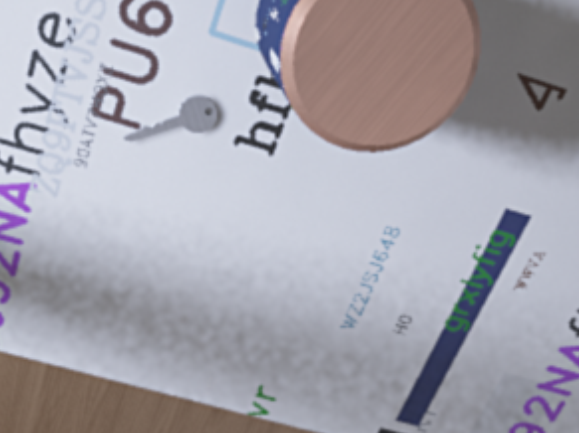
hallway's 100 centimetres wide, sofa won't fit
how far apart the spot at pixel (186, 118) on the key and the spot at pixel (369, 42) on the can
14 centimetres
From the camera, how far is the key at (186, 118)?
38 centimetres
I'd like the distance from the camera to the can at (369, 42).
27 centimetres
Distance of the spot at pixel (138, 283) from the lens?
42 centimetres
